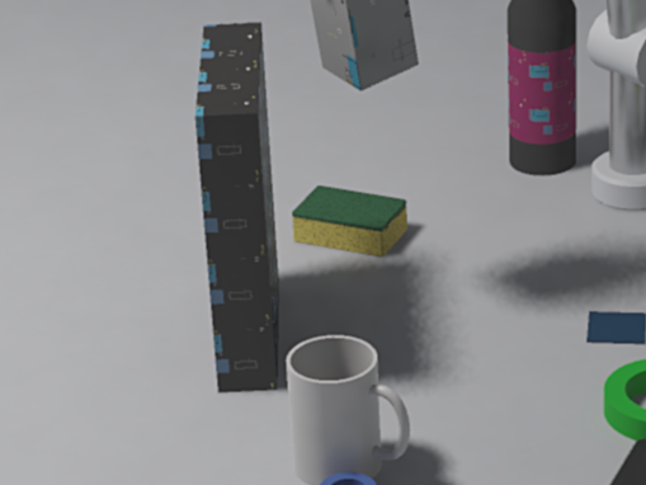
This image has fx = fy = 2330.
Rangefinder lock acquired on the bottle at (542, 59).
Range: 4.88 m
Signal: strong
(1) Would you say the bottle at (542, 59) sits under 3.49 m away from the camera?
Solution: No
